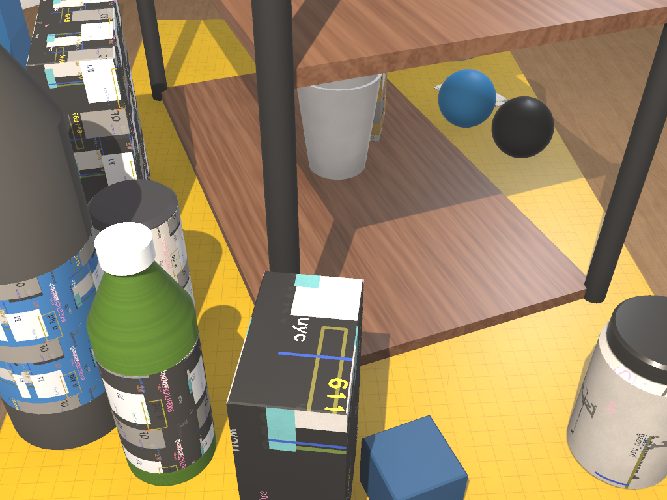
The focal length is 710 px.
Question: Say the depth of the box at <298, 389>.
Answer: 34.1 centimetres

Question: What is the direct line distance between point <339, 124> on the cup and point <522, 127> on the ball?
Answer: 20.2 centimetres

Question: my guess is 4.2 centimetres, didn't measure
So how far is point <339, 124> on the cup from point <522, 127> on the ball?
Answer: 20.2 centimetres

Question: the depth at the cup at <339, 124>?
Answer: 68.7 centimetres

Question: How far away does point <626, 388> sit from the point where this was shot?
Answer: 42.1 centimetres

